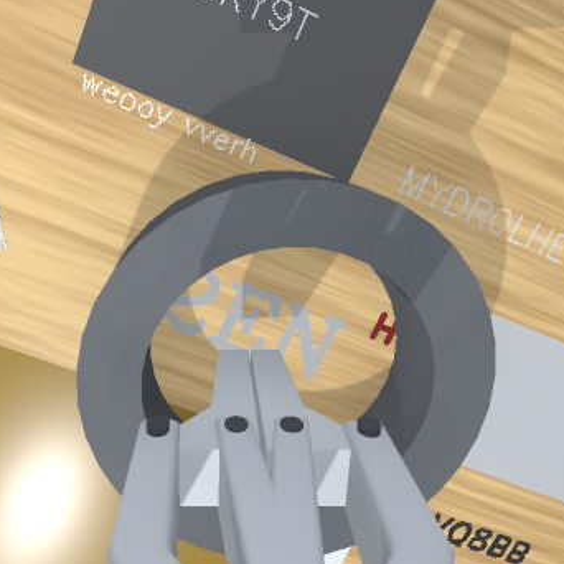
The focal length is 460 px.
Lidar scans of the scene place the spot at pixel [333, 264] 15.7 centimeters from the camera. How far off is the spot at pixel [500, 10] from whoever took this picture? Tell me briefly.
14.1 centimeters.

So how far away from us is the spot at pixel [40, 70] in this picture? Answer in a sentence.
The depth is 12.2 centimeters.

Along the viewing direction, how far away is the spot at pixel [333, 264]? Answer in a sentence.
That's 15.7 centimeters.

